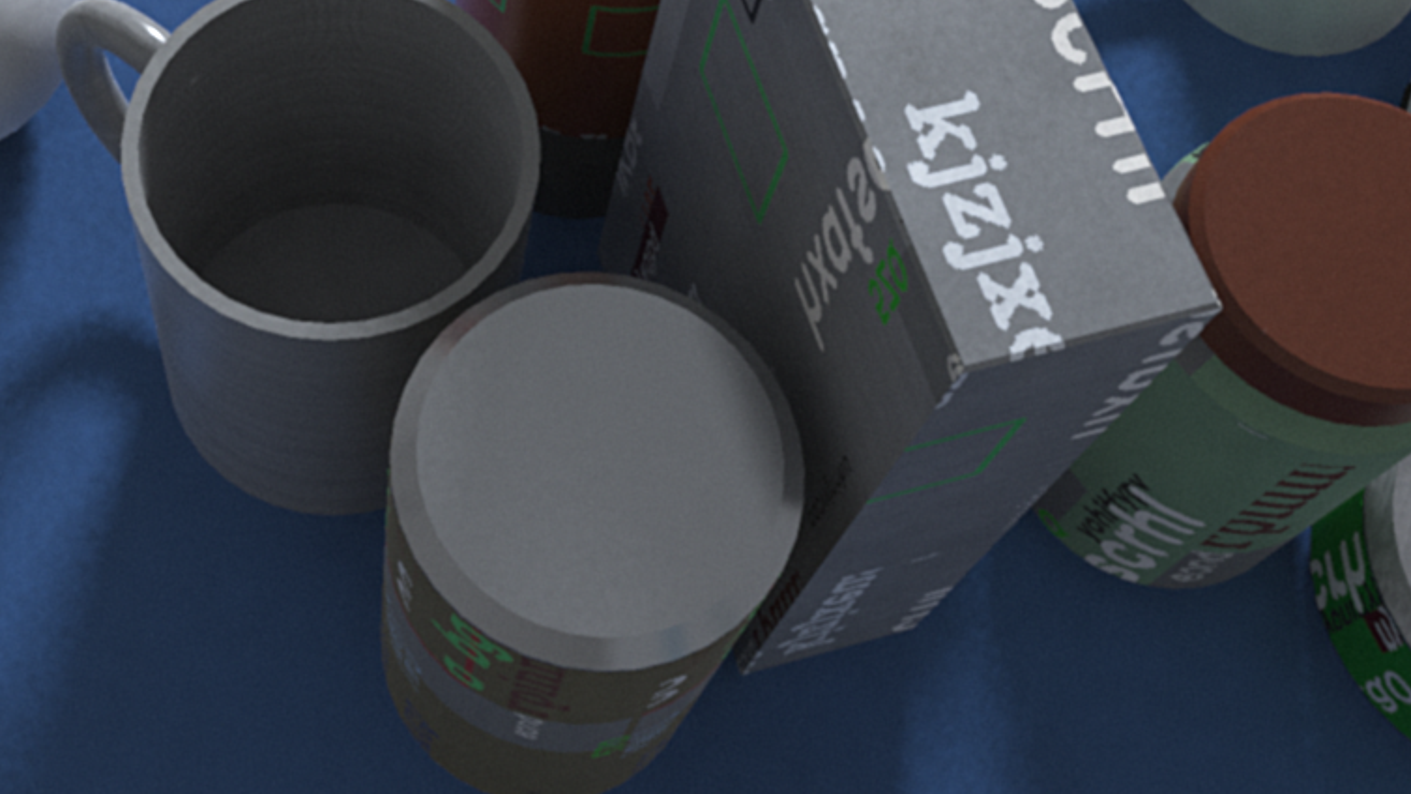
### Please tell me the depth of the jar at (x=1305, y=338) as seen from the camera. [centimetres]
The camera is 34.1 cm from the jar at (x=1305, y=338).

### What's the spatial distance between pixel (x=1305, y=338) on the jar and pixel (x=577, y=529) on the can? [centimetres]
They're about 13.2 cm apart.

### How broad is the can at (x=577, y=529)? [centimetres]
I'd say 6.2 cm.

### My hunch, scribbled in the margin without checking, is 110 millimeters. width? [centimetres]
About 6.2 cm.

